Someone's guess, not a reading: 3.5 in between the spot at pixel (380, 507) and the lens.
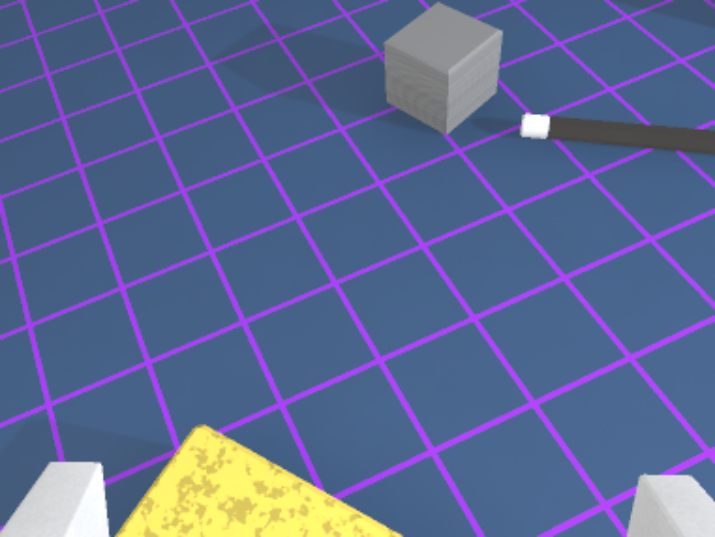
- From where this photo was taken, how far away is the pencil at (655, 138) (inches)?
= 12.7
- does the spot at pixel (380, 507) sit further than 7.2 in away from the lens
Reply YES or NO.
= YES
